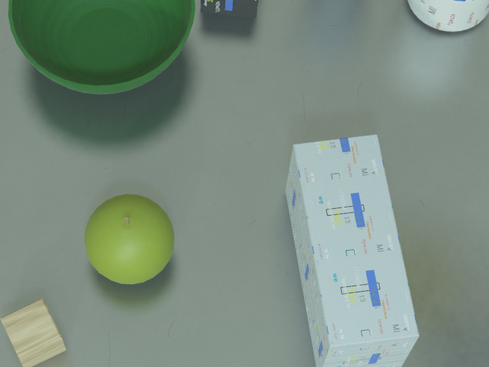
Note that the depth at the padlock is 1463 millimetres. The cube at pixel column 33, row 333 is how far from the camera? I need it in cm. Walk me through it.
True span ≈ 3.5 cm
Edges: (12, 343), (55, 324)
Span in the image = √((55 - 12)² + (343 - 324)²) = 47 px
Focal length ≈ 1260 px
Distance = focal length · true span / span in the image = 1260 · 3.5 / 47 = 93.8 cm
